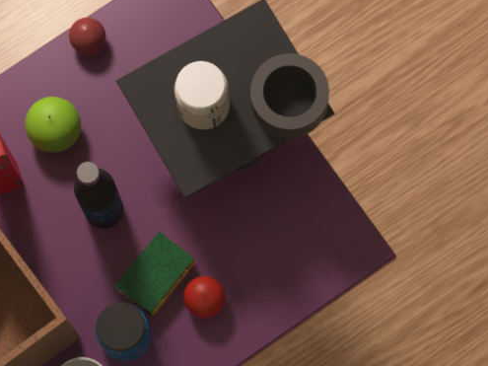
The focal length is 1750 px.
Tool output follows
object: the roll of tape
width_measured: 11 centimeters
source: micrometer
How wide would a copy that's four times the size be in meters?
0.44 metres
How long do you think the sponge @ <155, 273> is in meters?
Roughly 0.11 metres
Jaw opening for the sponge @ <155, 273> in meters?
Roughly 0.07 metres
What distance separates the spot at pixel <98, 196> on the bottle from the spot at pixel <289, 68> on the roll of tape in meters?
Roughly 0.33 metres
